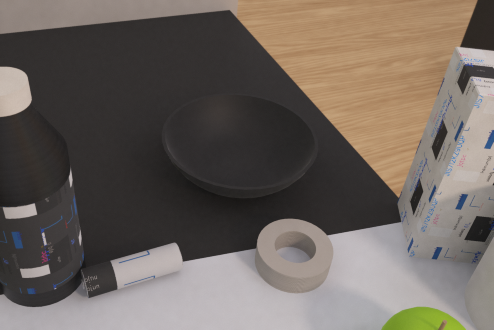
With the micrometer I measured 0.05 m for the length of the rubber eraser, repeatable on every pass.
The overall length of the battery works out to 0.07 m.
